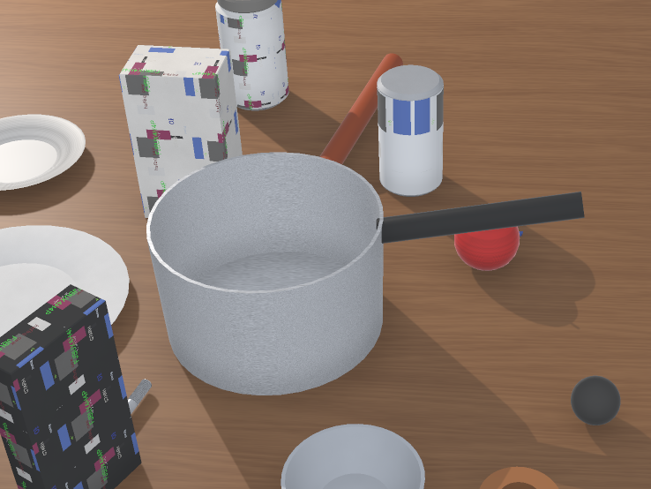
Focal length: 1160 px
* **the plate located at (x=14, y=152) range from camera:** 50.8 inches.
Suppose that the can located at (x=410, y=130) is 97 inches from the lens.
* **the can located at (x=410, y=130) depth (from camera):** 97 inches.
